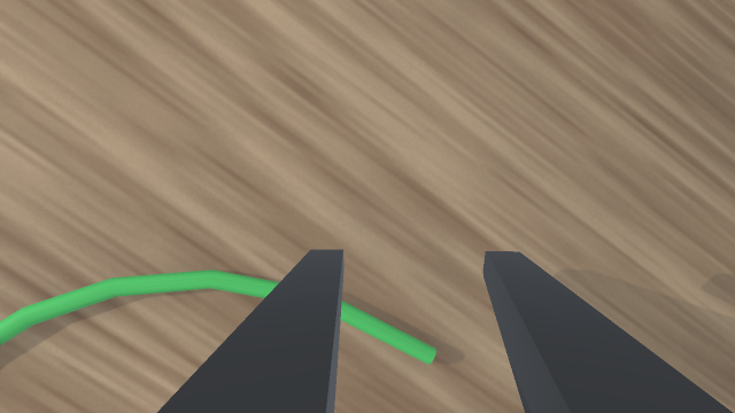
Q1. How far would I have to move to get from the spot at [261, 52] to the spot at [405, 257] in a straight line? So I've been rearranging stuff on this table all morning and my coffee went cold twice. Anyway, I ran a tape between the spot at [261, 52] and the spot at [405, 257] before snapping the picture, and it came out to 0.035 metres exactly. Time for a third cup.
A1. 0.035 metres

